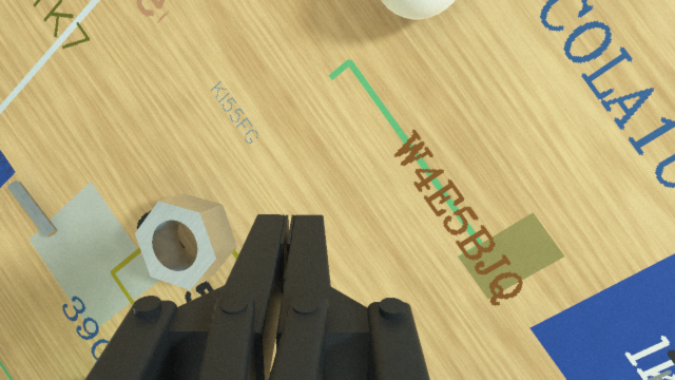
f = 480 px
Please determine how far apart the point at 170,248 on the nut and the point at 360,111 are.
About 11.7 cm
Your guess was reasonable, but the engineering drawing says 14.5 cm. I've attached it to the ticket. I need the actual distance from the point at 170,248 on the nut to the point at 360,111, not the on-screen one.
14.5 cm
